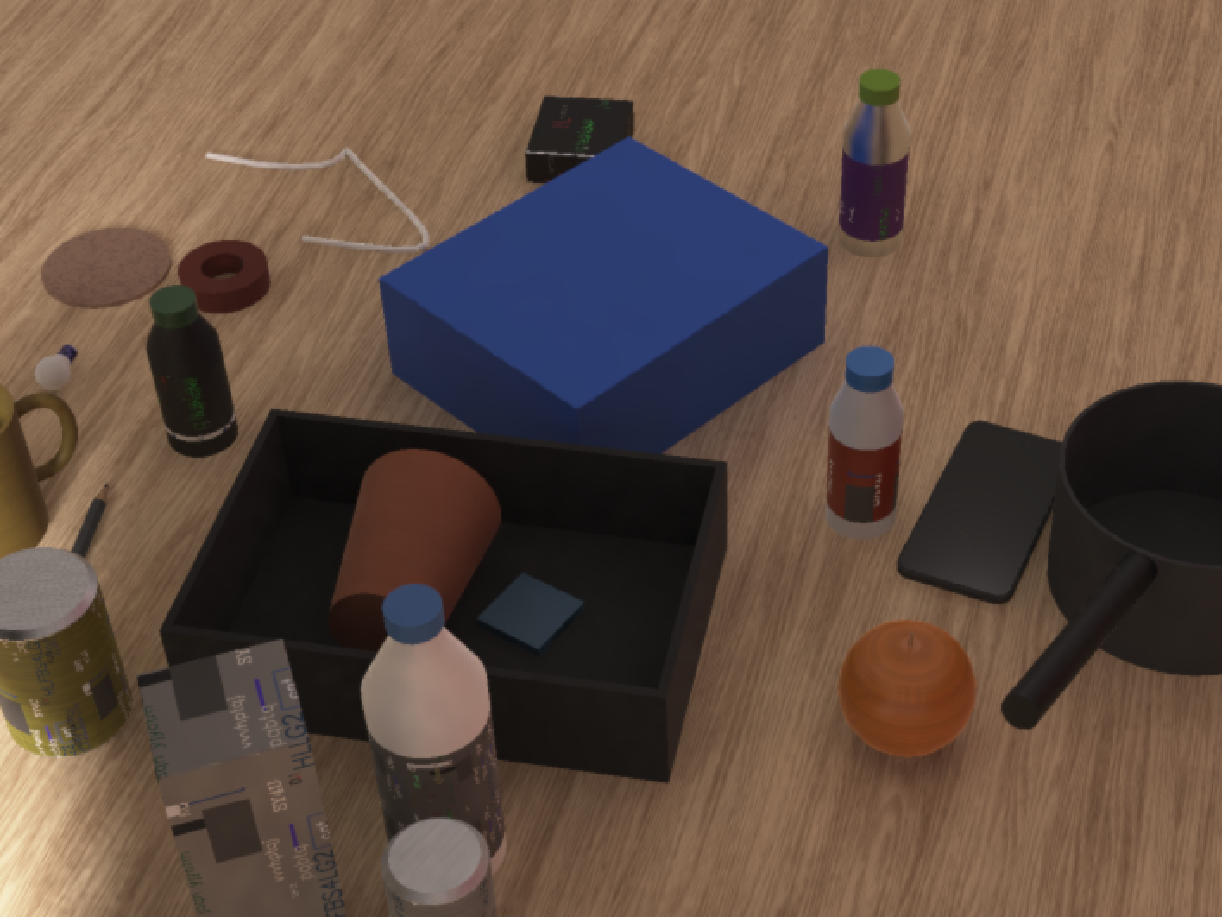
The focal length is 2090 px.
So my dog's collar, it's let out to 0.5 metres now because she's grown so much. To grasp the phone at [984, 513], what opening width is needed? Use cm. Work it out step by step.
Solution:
Depth ≈ 137.1 cm
Edge pixels: (935, 488), (1040, 536)
Span in pixels = √((1040 − 935)² + (536 − 488)²) = 115 px
True span = depth × span in pixels / focal length = 137.1 × 115 / 2090 = 7.5 cm
